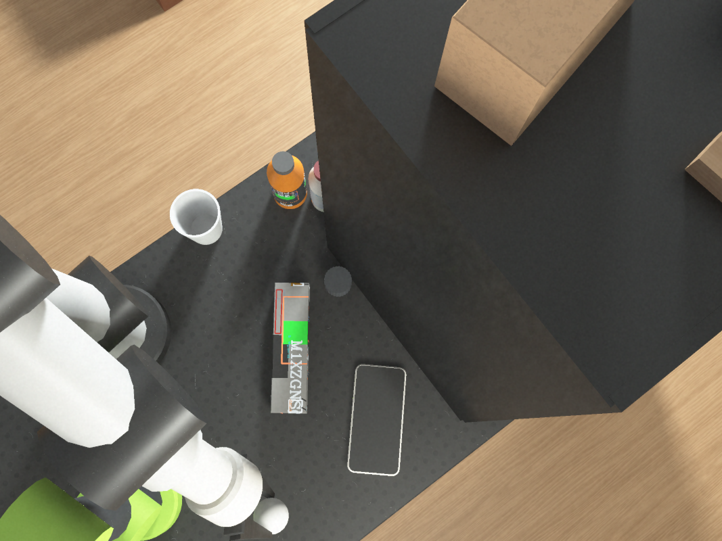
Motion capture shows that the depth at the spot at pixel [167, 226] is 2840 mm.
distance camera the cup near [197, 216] Depth: 1607 mm.
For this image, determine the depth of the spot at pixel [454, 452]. 1524 mm from the camera.
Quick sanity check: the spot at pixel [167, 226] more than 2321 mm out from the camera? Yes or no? yes
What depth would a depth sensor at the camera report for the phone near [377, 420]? The depth is 1523 mm.
